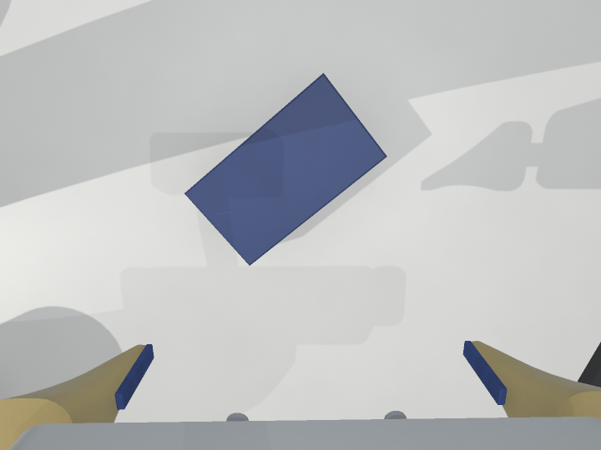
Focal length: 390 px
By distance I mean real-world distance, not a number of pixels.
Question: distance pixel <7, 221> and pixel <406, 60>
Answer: About 25.3cm

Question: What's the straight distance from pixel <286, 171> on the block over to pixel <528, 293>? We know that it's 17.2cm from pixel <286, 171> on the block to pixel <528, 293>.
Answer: 17.2cm

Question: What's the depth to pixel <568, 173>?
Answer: About 22.7cm

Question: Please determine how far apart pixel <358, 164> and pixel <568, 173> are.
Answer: About 12.8cm

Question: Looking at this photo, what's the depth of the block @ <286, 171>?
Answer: About 20.1cm

